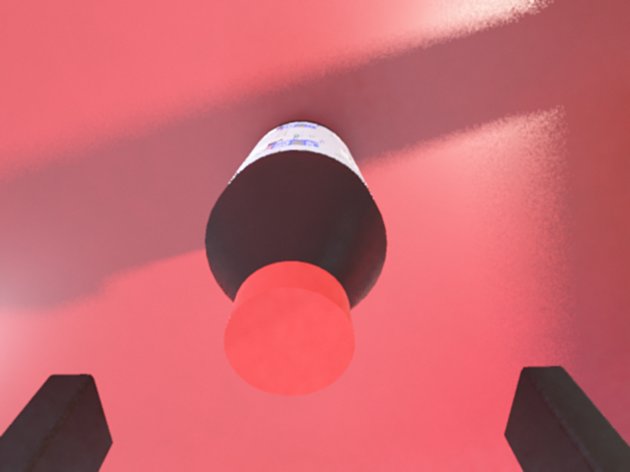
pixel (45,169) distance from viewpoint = 0.253 m
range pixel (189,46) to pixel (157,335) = 0.204 m
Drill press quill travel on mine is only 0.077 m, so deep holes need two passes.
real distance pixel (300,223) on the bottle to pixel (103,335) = 0.257 m
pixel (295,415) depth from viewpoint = 0.333 m
